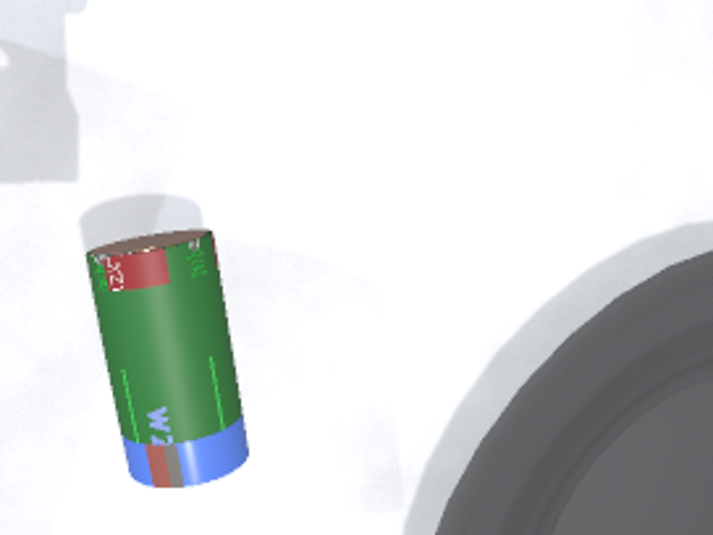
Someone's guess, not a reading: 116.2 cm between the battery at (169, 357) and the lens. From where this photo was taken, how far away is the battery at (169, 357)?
18.1 cm
